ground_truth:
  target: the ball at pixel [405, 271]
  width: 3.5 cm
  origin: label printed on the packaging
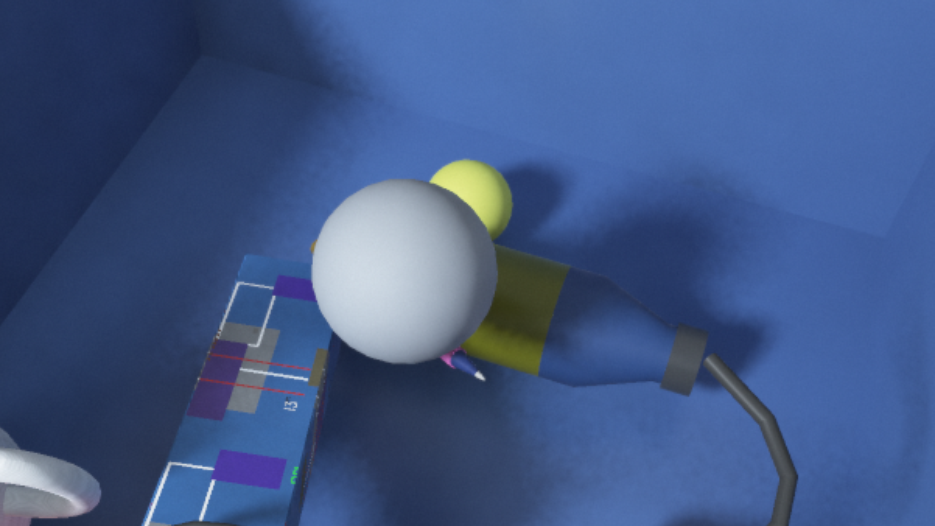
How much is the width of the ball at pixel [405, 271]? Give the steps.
Actual size = 3.5 cm, as given
Answer: 3.5 cm
